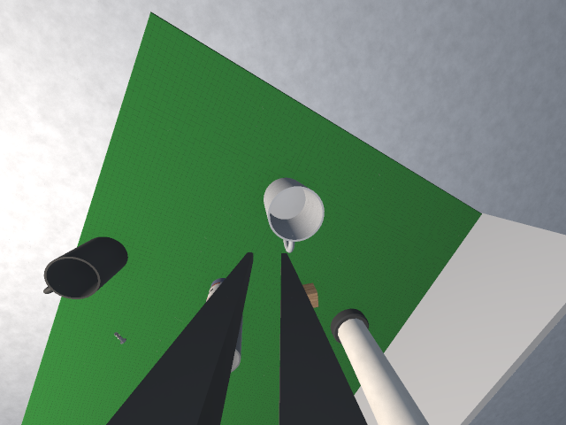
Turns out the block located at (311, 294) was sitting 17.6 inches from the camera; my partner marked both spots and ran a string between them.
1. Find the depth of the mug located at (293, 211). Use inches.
~16.7 inches.
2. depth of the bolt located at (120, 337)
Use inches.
~17.5 inches.
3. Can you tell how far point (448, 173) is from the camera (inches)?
~53.2 inches.
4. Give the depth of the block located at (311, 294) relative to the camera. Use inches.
17.6 inches.
